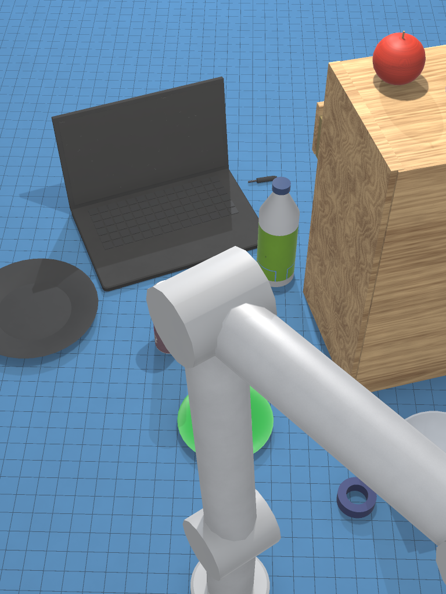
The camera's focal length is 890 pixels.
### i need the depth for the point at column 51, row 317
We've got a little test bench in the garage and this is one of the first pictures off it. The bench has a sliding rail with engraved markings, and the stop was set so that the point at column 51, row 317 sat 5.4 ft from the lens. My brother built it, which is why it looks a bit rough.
5.4 ft

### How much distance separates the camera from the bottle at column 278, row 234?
5.2 ft

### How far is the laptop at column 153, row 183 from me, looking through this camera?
6.1 ft

